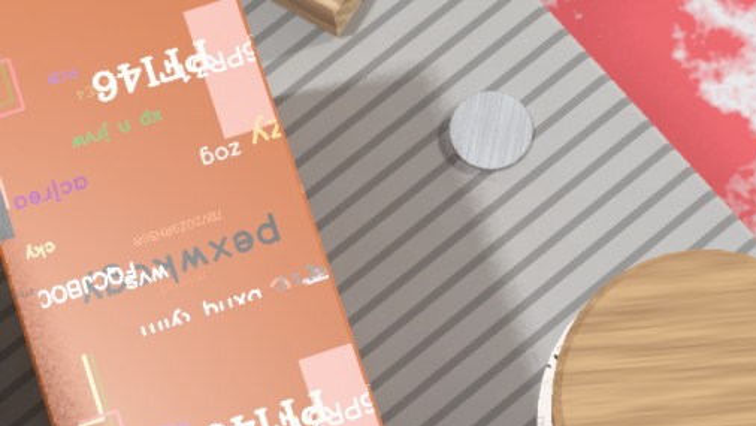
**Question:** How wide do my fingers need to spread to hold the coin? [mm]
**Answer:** About 22 millimetres

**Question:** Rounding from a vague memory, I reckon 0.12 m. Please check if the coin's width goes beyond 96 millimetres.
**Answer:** Nope

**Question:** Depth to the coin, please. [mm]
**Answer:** About 691 millimetres

